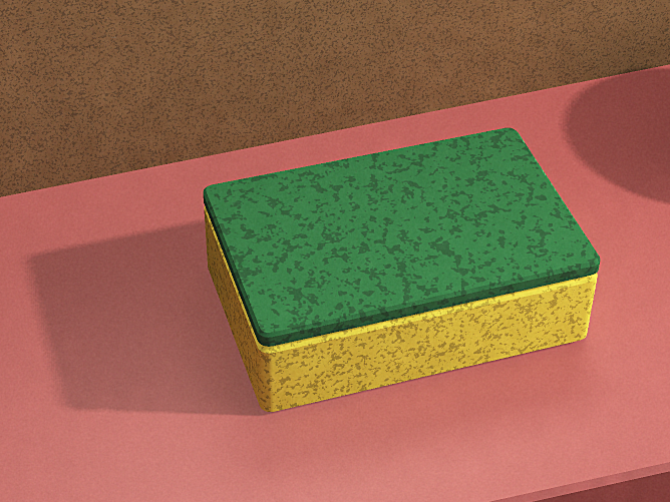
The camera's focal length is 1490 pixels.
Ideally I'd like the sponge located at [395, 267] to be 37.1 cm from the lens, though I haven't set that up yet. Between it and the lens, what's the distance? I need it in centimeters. 47 cm
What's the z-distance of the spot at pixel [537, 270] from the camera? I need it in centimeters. 47 cm
